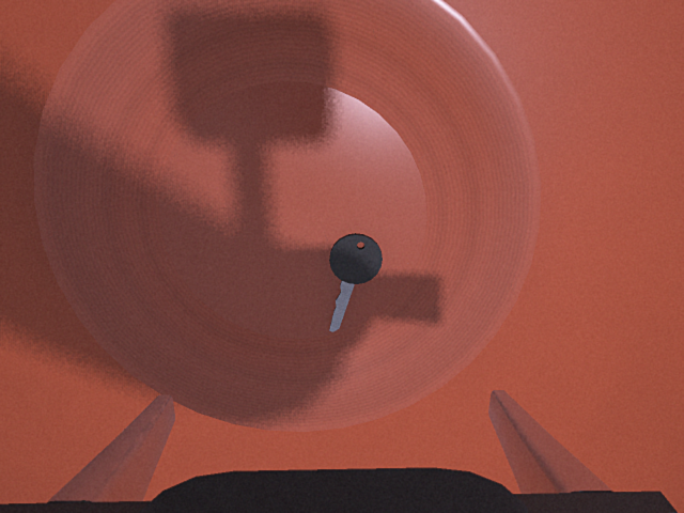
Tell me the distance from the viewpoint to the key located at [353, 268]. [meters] 0.242m
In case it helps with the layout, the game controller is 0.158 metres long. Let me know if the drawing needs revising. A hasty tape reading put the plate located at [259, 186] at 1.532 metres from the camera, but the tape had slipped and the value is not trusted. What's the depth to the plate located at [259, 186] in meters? 0.229m
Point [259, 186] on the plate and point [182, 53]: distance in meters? 0.066m
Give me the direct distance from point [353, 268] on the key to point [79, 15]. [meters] 0.169m
